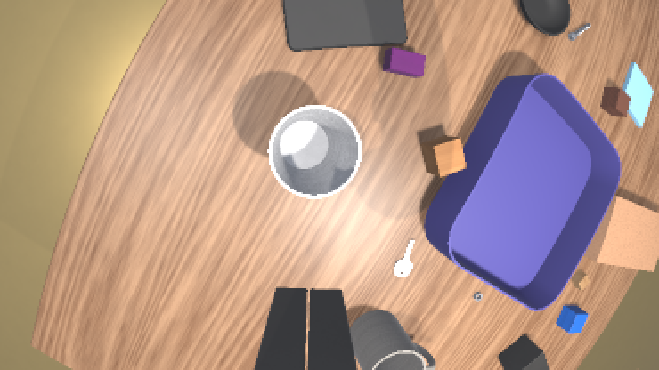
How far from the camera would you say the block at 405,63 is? ~40.7 cm.
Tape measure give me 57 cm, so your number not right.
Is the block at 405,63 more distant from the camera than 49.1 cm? Yes.
